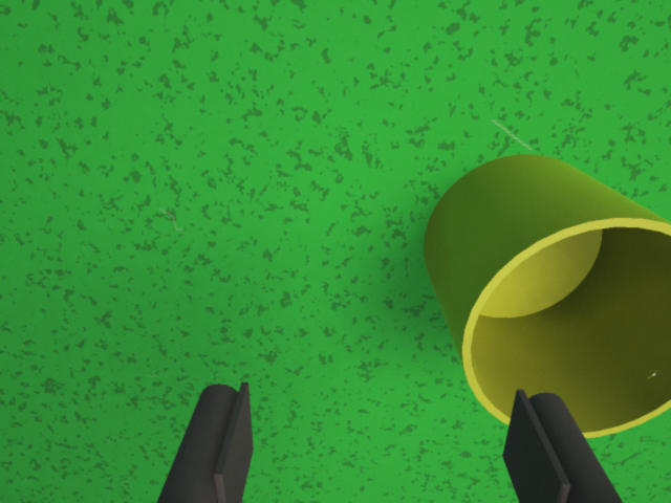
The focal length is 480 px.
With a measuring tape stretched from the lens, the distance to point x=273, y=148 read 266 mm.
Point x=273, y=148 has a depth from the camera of 266 mm.
